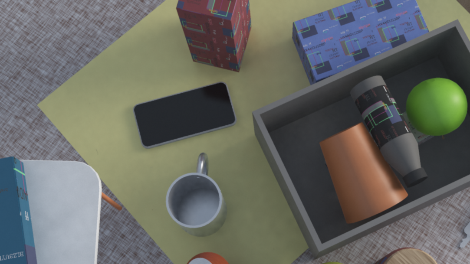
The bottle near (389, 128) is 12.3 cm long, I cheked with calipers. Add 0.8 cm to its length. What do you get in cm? 13.1 cm.
